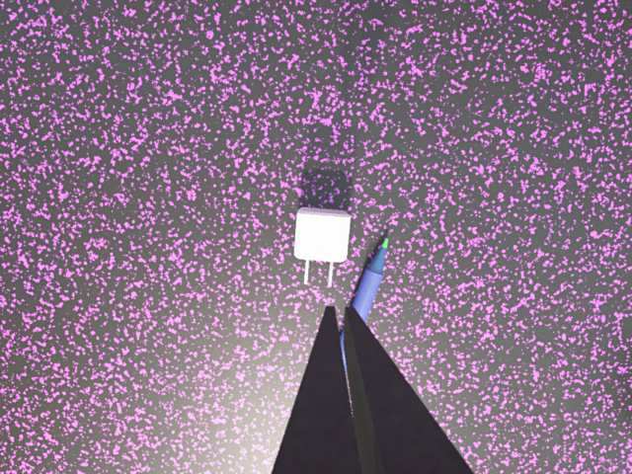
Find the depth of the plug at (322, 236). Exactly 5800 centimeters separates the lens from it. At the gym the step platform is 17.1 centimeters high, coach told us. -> Roughly 20.8 centimeters. The 5800 centimeters figure must have the wrong number or unit.
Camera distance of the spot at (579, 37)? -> 21.5 centimeters
